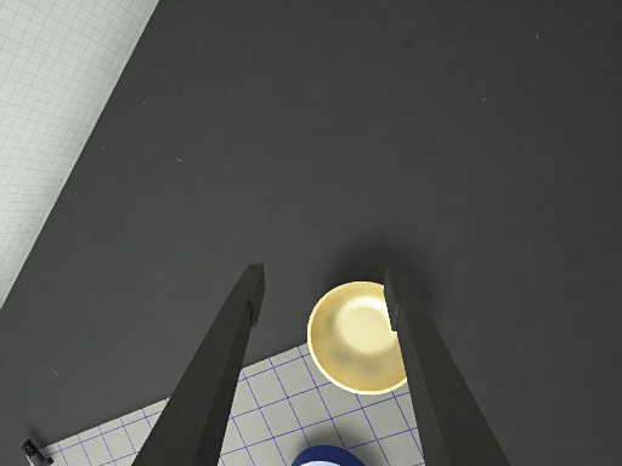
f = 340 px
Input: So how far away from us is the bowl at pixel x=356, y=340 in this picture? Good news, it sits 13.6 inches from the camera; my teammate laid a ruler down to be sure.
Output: 13.6 inches
